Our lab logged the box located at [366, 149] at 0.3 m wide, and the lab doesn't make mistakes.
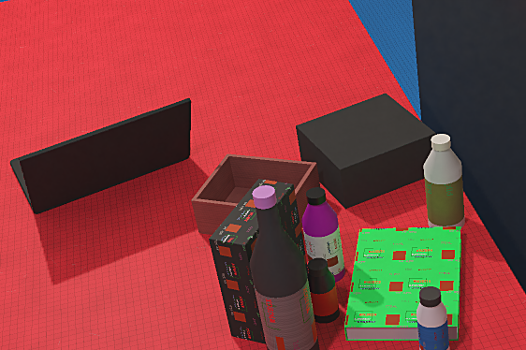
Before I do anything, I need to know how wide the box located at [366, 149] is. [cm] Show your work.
True size = 30.0 cm, as given
So the width is 30.0 cm.
